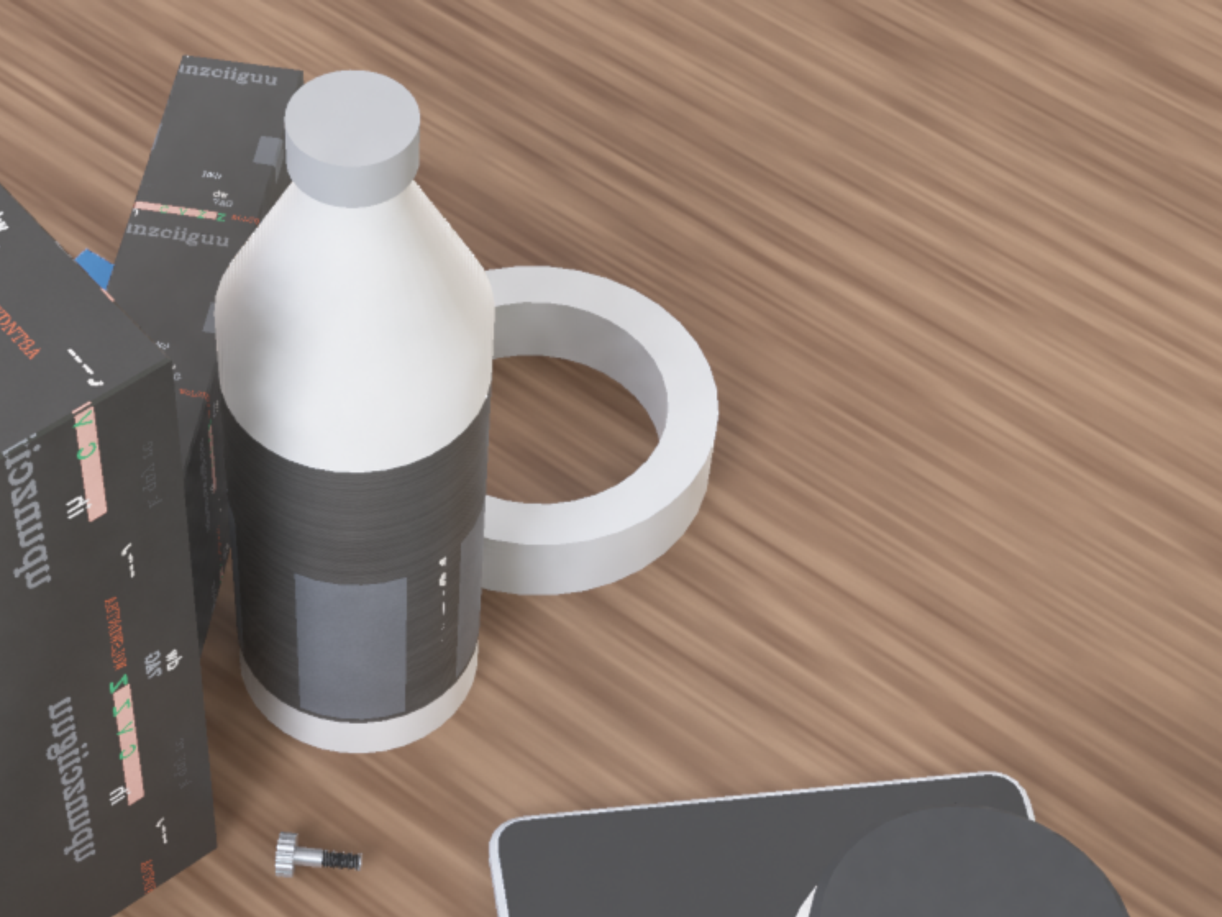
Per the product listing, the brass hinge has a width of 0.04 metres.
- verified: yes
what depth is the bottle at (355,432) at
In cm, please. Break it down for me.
Physical size: about 6.5 cm
Endpoints: (222, 411), (489, 411)
Size in pixels = 489 - 222 = 267 px
Focal length: about 2820 px
Distance = focal length * physical size / size in pixels = 2820 * 6.5 / 267 = 68.7 cm
